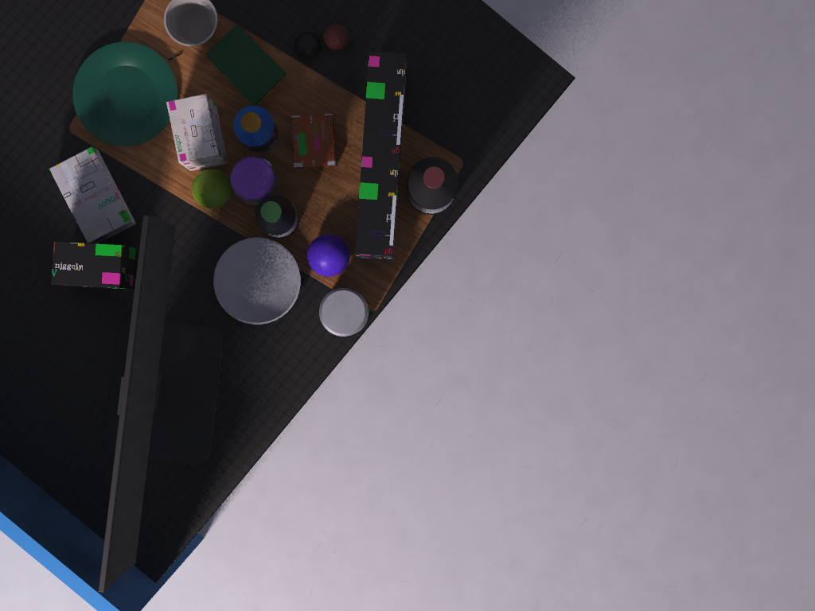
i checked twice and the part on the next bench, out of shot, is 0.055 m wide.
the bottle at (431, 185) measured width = 0.08 m.
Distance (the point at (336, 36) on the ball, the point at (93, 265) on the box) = 0.52 m.
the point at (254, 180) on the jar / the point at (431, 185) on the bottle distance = 0.33 m.
